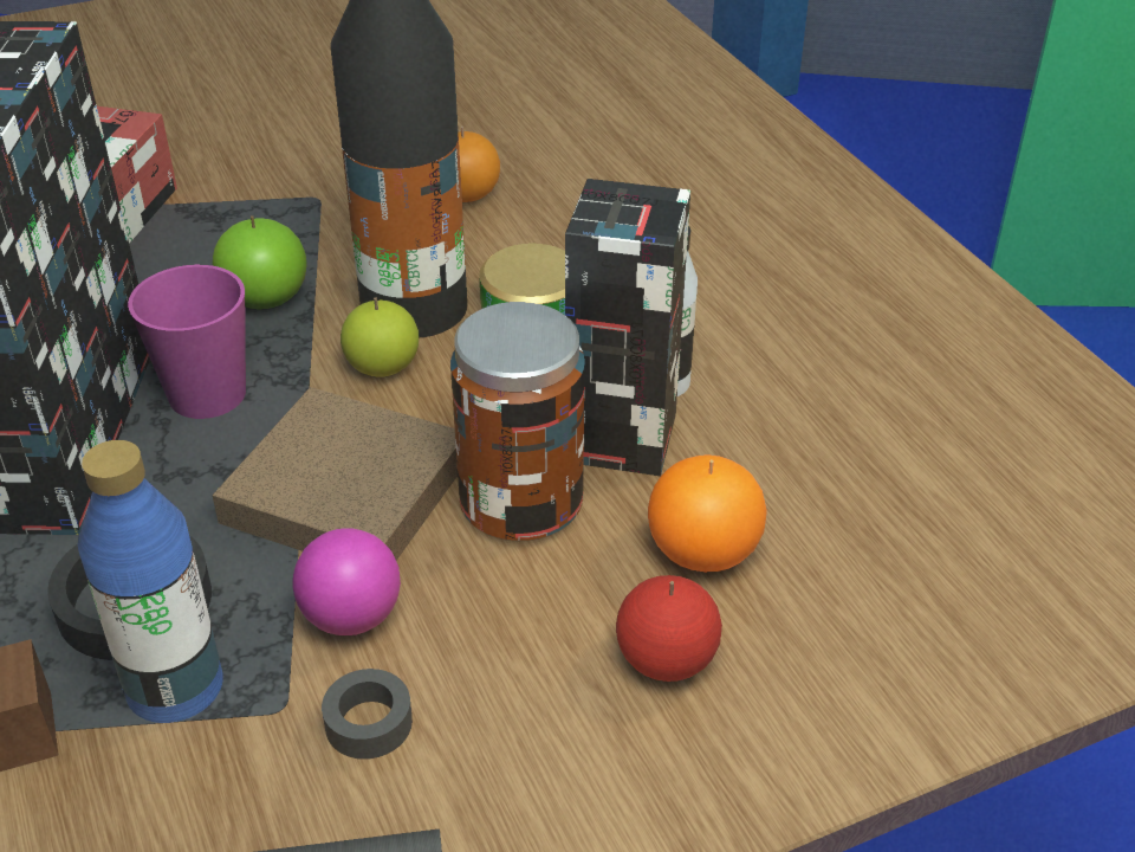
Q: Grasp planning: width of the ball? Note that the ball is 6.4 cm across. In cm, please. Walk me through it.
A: Actual size ≈ 6.4 cm (your figure)
So the width is 6.4 cm.
